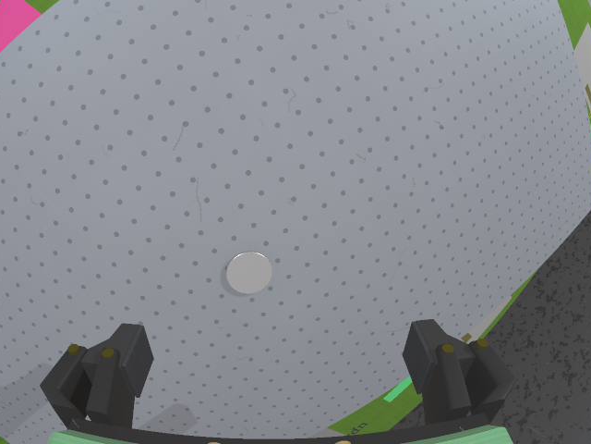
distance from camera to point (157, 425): 18.7 centimetres
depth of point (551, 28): 17.3 centimetres
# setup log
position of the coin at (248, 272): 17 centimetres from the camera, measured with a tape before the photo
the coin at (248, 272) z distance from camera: 17 centimetres
